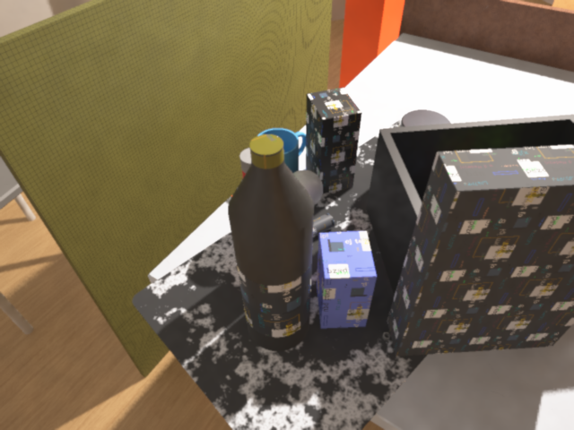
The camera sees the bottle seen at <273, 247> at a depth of 41.1 cm.
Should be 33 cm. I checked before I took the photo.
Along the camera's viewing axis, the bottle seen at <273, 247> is 33 cm out.
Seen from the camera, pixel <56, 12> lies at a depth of 188.9 cm.
